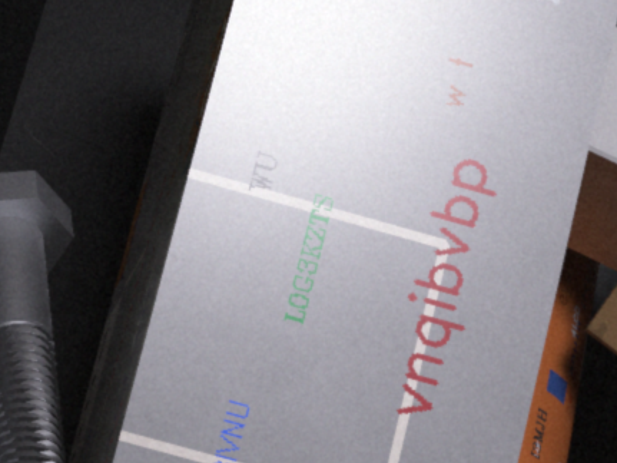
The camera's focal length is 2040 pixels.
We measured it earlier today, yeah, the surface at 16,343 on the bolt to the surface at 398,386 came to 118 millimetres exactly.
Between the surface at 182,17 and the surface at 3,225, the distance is 192 millimetres.
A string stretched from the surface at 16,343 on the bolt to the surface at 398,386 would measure 118 millimetres.
